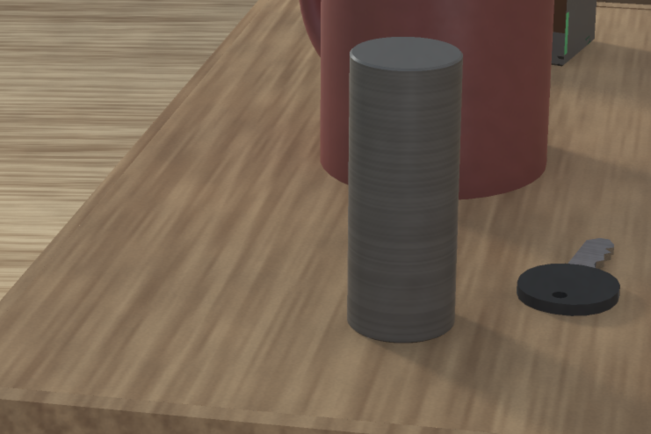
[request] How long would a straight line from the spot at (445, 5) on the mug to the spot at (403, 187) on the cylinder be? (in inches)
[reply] 4 in
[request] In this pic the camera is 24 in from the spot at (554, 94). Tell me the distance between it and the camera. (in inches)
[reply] 24 in
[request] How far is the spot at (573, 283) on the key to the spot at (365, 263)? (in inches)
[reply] 2 in
